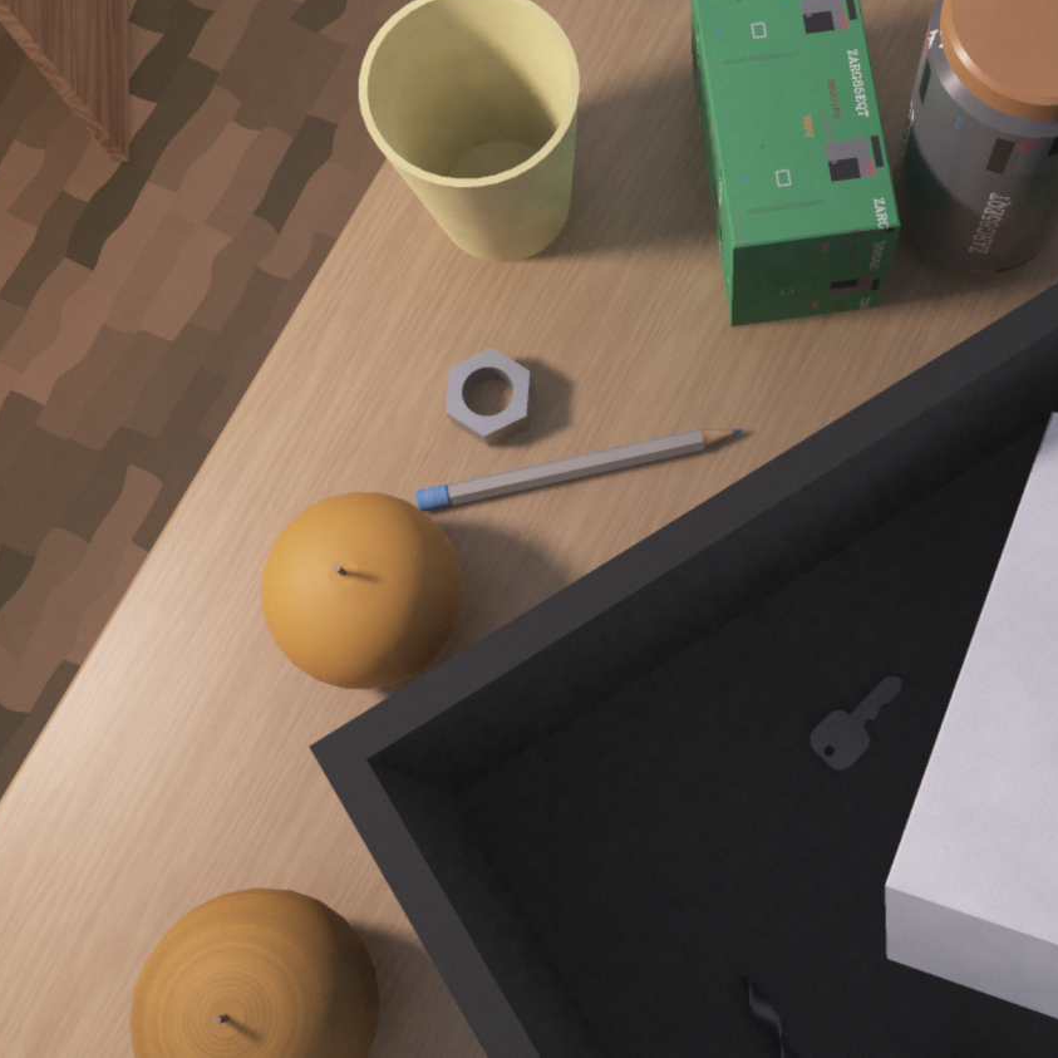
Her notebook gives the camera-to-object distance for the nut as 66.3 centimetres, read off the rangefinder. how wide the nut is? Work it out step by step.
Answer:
Depth: about 66.3 cm (given)
Endpoints: (448, 417), (531, 377)
Size in the image = sqrt((531 - 448)^2 + (417 - 377)^2) = 92 px
Focal length: about 1670 px
Real size = depth * size in the image / focal length = 66.3 * 92 / 1670 = 3.7 cm
